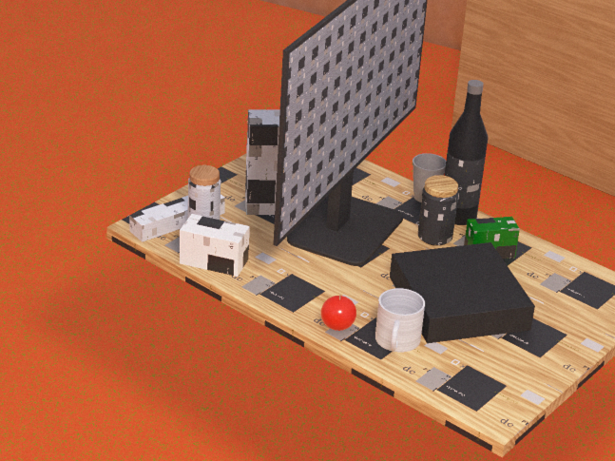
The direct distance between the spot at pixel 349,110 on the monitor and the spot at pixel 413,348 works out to 1.5 ft.
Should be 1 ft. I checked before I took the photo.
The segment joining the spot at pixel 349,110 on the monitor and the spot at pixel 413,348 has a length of 1 ft.
